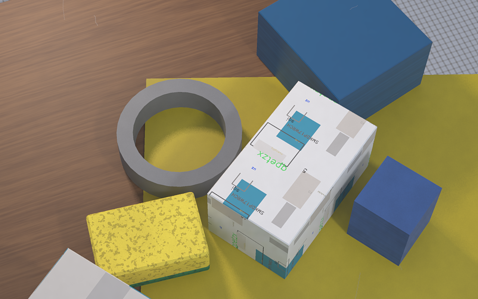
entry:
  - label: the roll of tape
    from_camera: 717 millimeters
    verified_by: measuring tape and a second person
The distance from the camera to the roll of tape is 717 millimeters.
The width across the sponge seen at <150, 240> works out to 70 millimeters.
